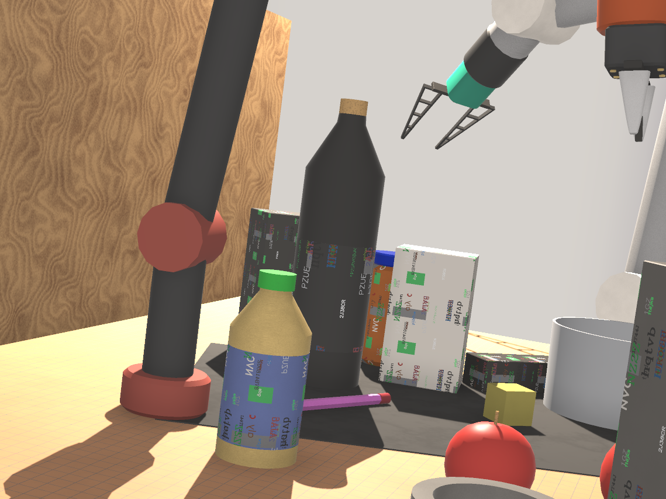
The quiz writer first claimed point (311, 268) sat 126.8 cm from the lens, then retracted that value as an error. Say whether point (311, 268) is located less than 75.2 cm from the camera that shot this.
No
